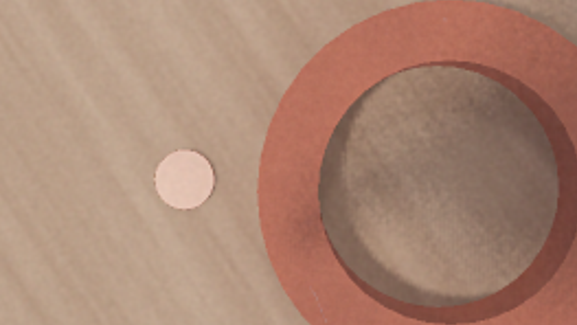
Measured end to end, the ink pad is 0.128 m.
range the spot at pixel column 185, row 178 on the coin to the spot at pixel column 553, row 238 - 0.116 m.
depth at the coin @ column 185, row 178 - 0.271 m.
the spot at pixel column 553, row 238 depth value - 0.264 m.
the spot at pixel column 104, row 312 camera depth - 0.275 m.
